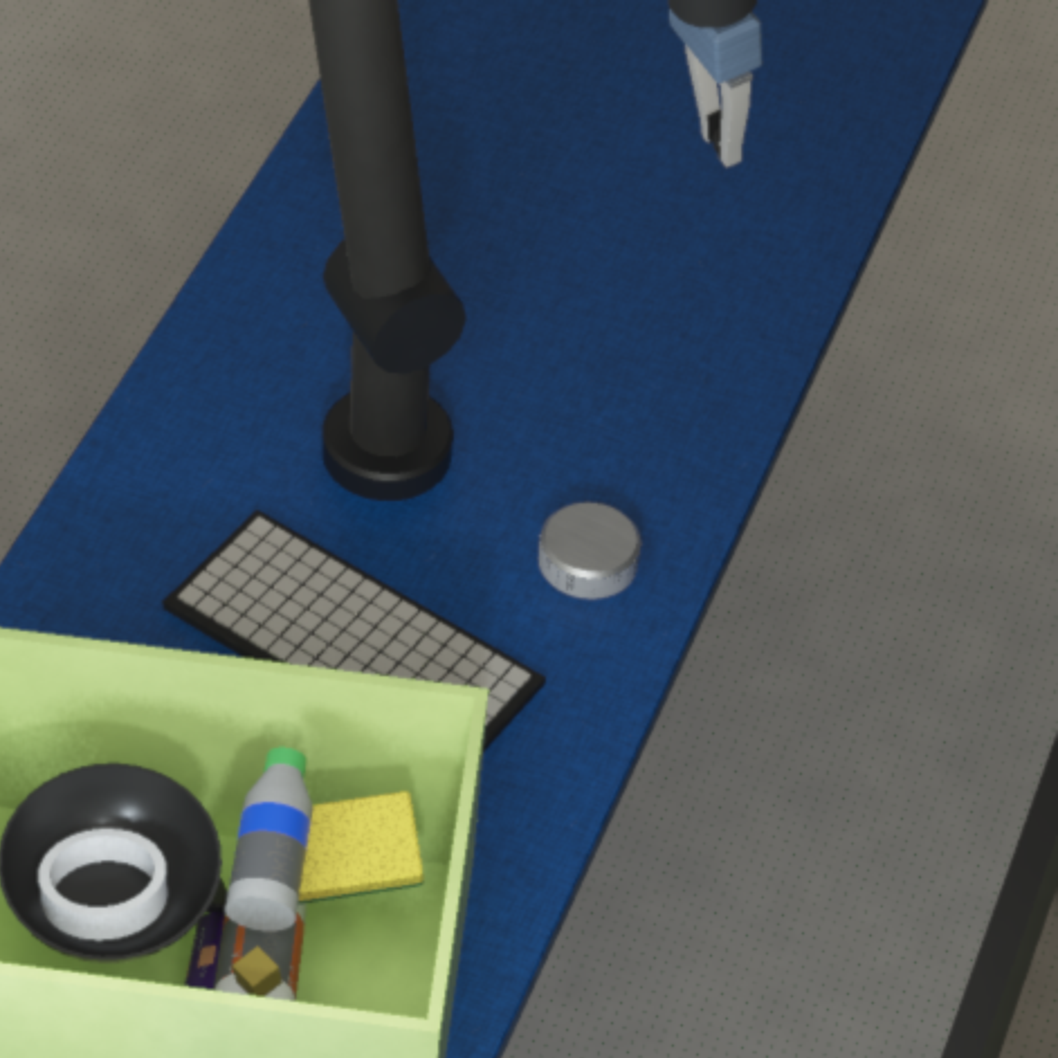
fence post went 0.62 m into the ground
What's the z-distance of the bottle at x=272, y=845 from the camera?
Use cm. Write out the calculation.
True size ≈ 5.0 cm
Endpoints: (238, 833), (307, 844)
Size in pixels = √((307 - 238)² + (844 - 833)²) = 70 px
Focal length ≈ 3230 px
Distance from the camera = focal length · true size / size in pixels = 3230 · 5.0 / 70 = 230.7 cm
